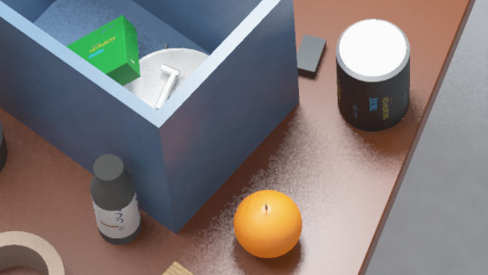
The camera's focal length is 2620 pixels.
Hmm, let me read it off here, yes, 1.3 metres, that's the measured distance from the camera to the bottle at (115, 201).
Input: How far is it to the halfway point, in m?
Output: That comes to 0.65 metres.
